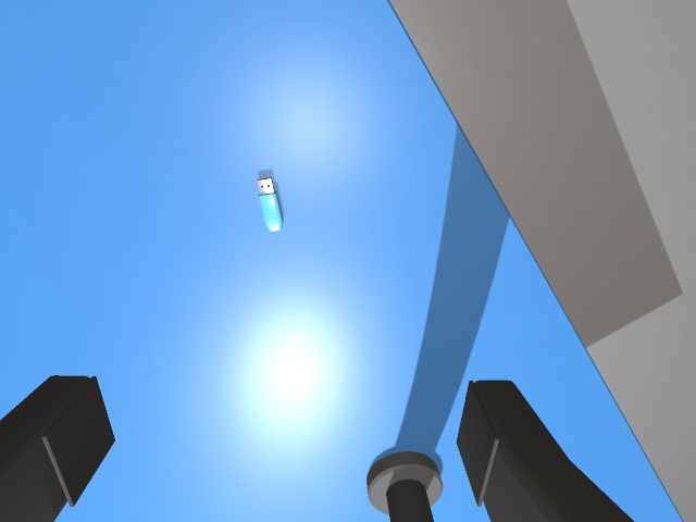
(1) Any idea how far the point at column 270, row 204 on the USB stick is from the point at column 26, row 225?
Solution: about 20.6cm
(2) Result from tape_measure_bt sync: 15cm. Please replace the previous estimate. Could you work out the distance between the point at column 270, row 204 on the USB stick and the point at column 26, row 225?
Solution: 15cm
